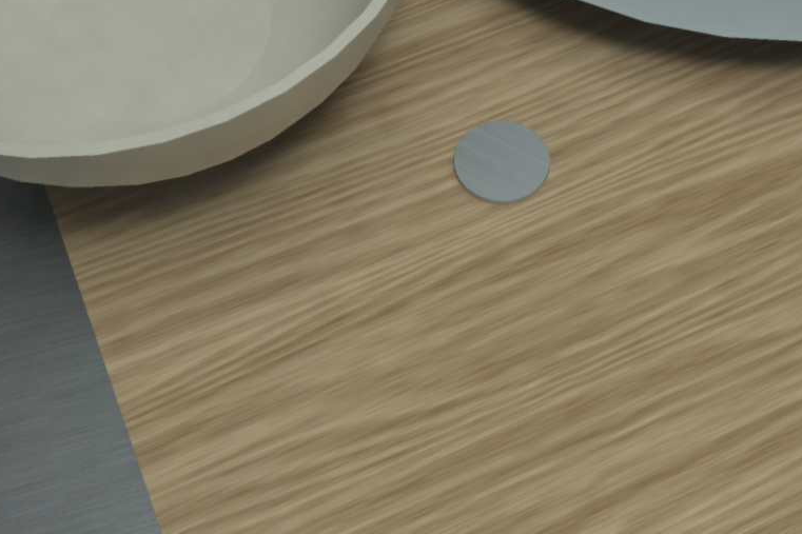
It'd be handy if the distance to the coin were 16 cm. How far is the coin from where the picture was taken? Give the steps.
Real size ≈ 2.5 cm
Edges: (453, 162), (549, 162)
Size in pixels = 549 − 453 = 96 px
Focal length ≈ 1180 px
Depth = focal length × real size / size in pixels = 1180 × 2.5 / 96 = 30.7 cm
